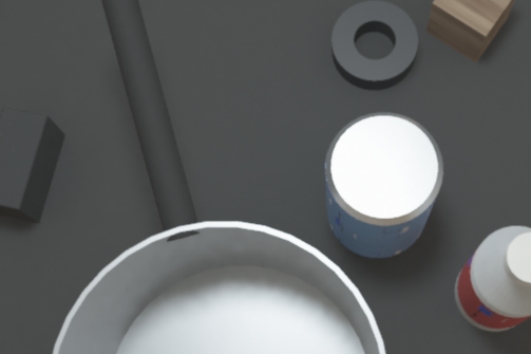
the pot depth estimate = 62 centimeters
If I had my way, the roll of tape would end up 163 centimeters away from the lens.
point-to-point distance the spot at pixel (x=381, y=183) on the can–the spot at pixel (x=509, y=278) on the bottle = 10 centimeters
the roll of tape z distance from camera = 66 centimeters
